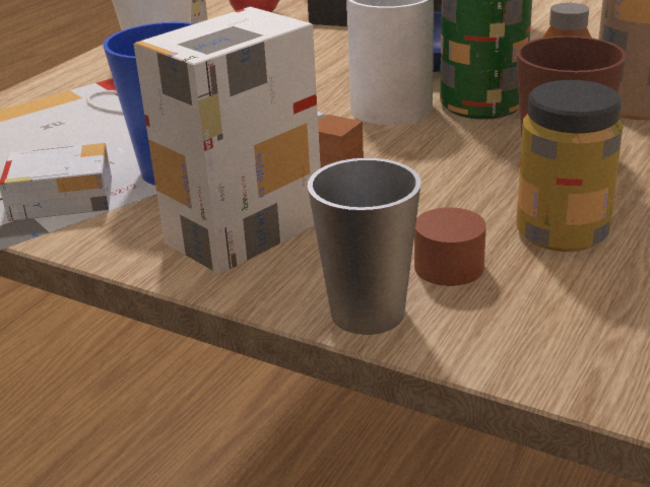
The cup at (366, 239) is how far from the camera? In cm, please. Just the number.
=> 54.2
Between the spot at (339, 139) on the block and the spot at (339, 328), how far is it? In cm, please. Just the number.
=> 22
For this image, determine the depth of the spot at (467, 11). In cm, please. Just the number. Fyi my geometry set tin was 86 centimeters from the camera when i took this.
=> 81.2
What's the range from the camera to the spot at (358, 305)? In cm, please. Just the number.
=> 57.3
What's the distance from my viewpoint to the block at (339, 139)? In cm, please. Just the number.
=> 76.4
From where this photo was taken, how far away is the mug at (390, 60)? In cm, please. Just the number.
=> 83
